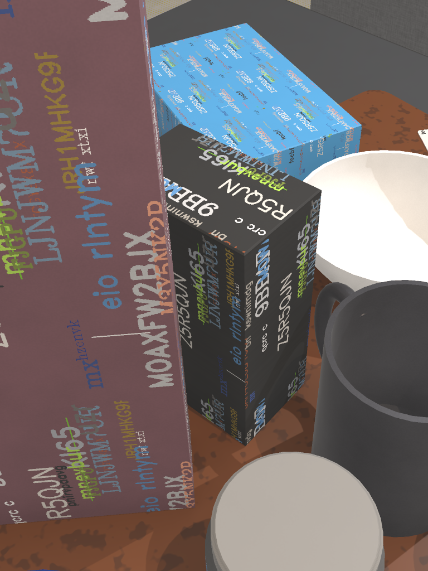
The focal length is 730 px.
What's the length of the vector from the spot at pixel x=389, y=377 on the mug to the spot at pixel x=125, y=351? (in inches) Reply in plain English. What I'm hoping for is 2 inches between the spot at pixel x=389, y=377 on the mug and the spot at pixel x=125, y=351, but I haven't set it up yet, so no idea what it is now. That's roughly 7 inches.
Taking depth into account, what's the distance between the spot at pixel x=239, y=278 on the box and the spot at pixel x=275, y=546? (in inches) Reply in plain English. ~5 inches
